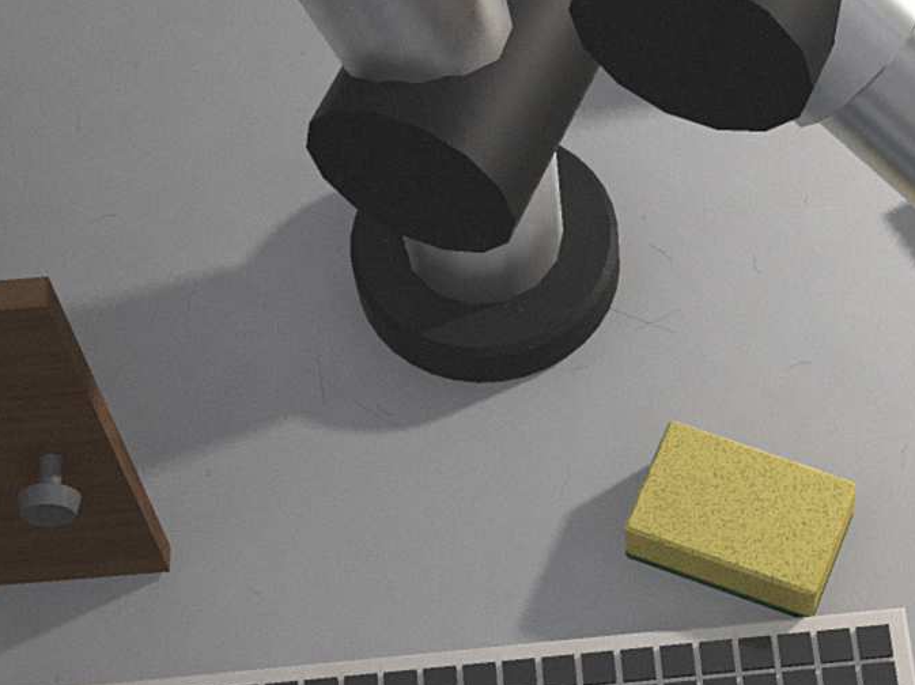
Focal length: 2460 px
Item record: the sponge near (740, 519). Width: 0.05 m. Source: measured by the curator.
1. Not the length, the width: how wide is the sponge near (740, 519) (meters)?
0.05 m
